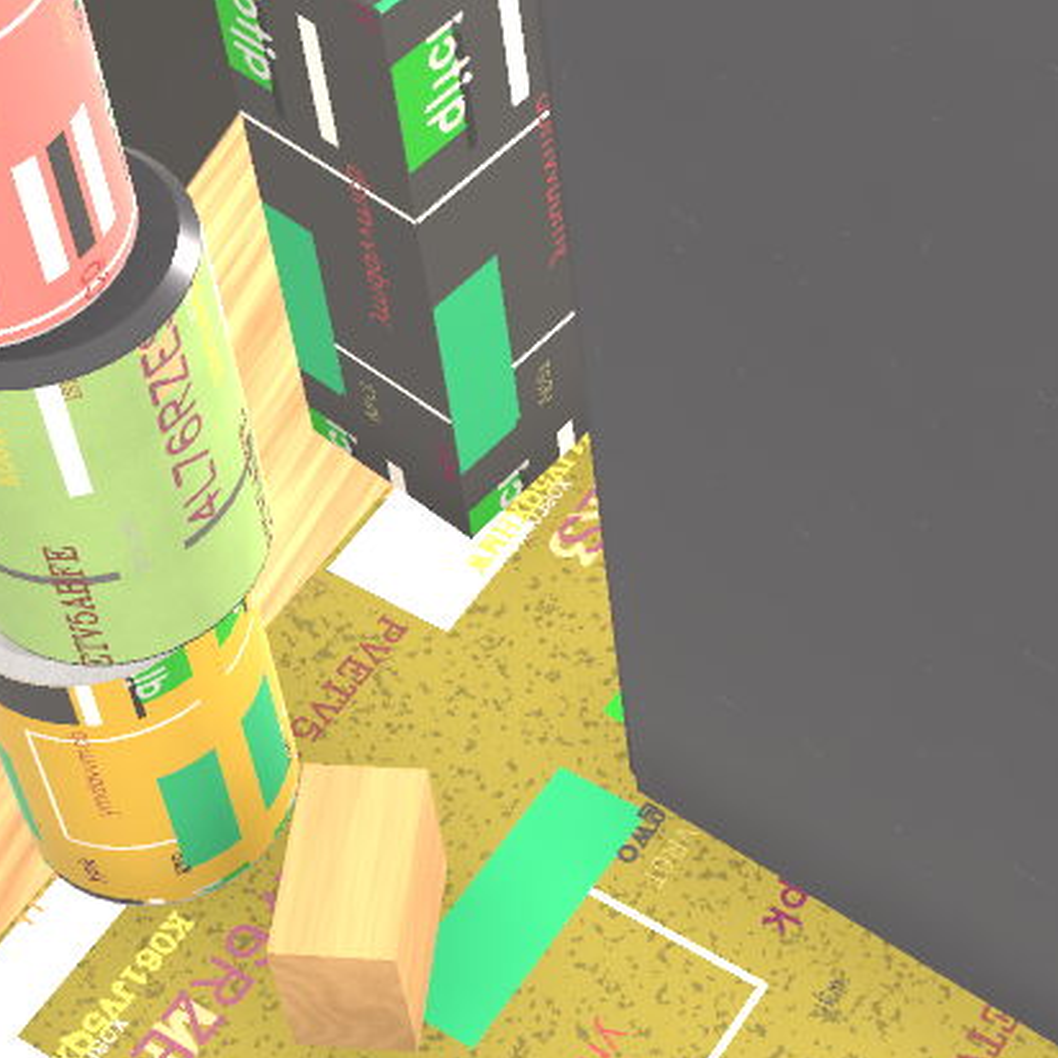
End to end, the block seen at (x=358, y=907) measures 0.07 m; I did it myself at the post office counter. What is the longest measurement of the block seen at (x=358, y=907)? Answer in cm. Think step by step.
True size = 7.0 cm (given)
Answer: 7.0 cm
